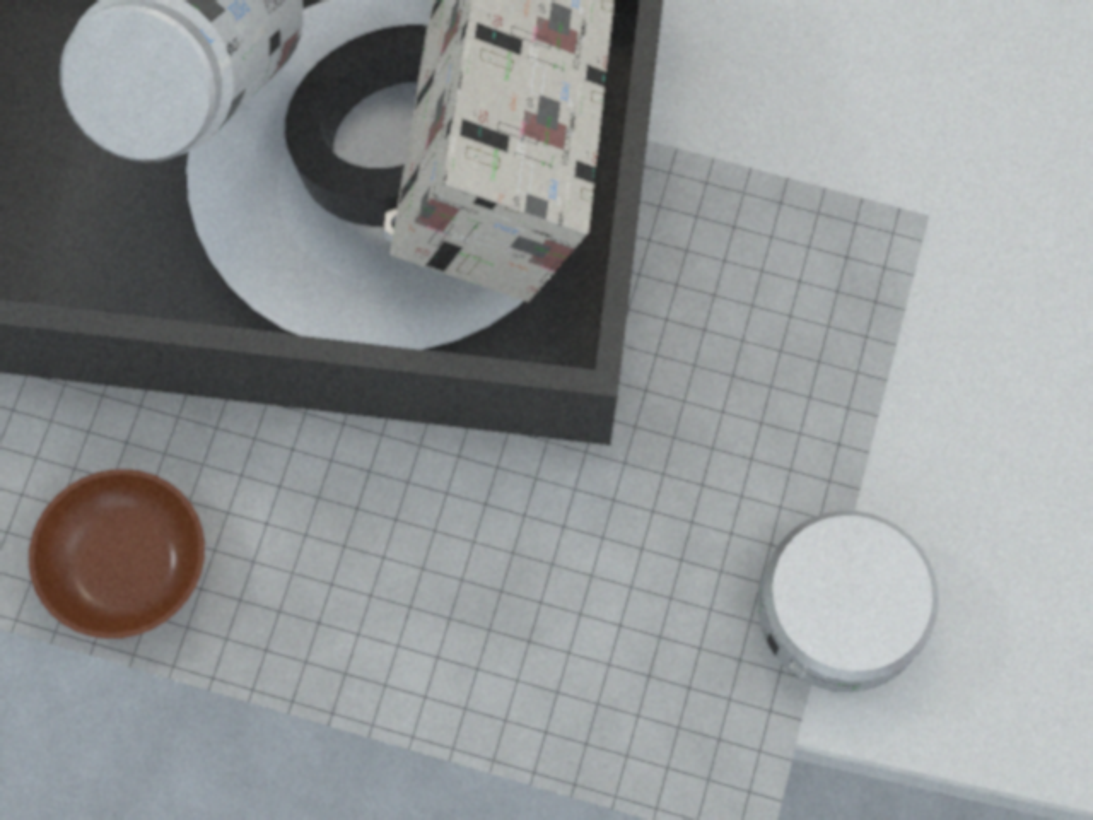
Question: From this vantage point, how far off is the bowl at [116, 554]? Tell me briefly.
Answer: I'd say 104.4 cm.

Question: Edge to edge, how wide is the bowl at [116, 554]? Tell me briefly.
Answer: I'd put it at 8.5 cm.

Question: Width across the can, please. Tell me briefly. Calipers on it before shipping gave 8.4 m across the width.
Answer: That 8.4 m doesn't fit this picture. I'd estimate 8.4 cm.

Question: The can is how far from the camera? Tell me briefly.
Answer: About 101 cm from the camera.

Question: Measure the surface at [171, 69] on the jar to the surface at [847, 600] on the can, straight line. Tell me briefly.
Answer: ~40.4 cm

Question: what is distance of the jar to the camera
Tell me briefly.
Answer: The camera is 95 cm from the jar.

